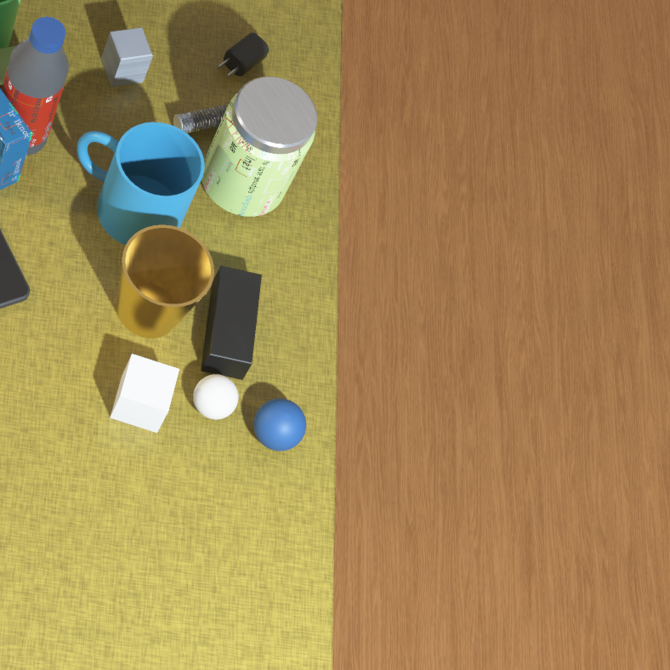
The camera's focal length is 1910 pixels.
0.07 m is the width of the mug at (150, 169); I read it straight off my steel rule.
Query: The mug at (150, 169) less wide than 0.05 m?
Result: no
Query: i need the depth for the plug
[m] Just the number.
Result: 1.35
